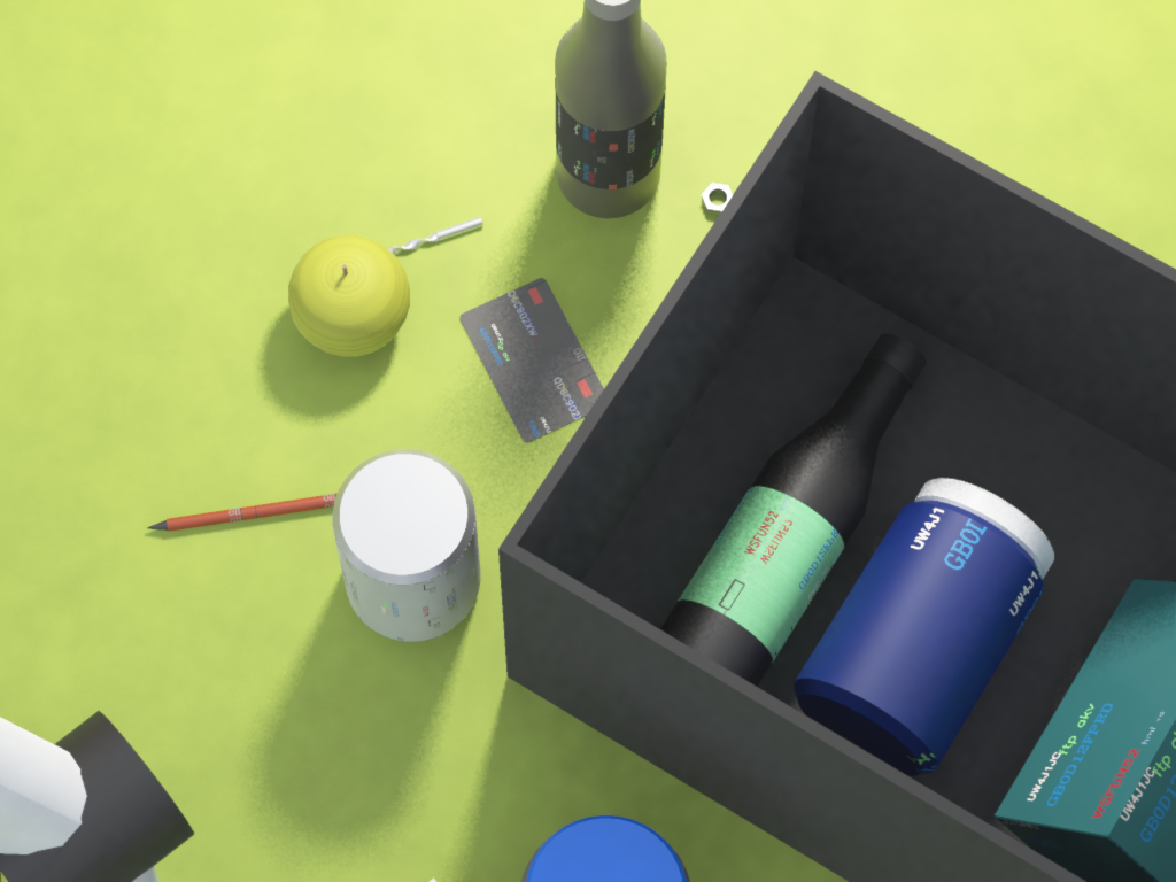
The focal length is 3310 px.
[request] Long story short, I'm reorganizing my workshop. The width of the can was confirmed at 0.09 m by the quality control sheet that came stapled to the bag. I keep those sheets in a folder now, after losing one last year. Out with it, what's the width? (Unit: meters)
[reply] 0.09 m
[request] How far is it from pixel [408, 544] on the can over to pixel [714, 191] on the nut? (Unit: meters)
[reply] Around 0.4 m
